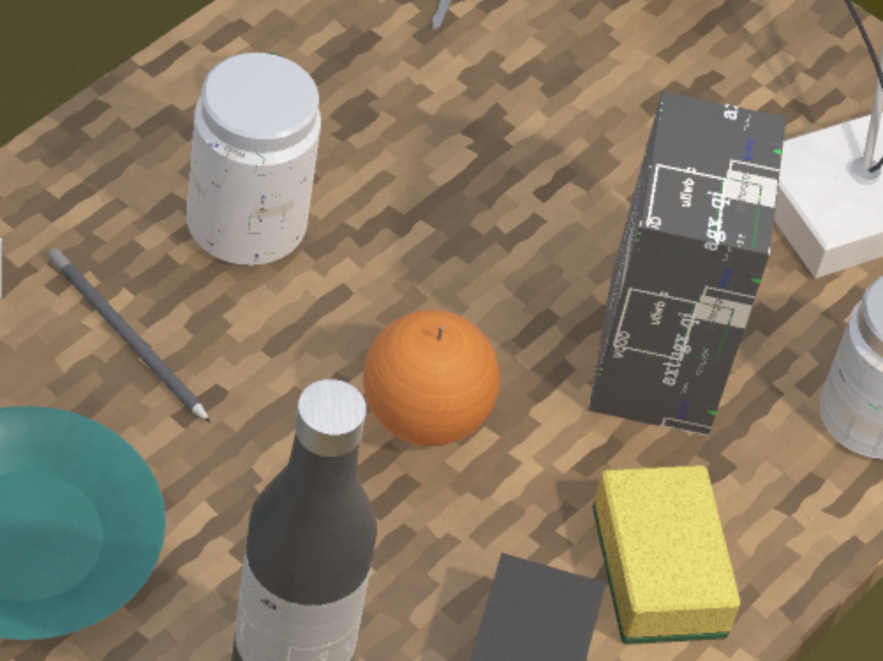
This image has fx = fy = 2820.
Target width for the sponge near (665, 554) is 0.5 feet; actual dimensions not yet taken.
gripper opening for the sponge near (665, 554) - 0.2 feet
